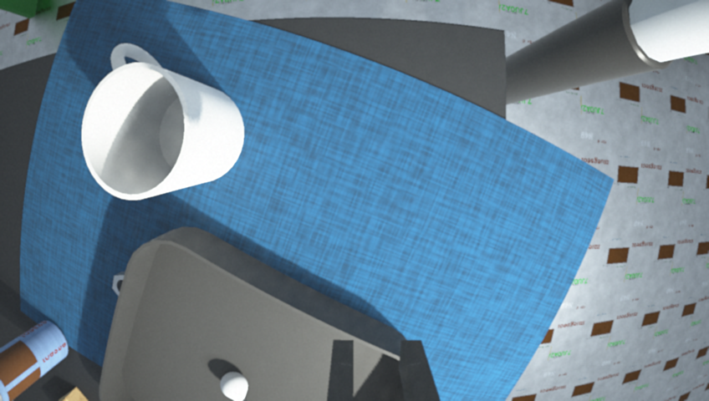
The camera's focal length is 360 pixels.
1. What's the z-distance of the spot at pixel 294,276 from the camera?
Depth: 313 millimetres.
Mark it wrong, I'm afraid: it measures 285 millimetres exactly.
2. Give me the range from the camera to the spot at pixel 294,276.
It's 285 millimetres.
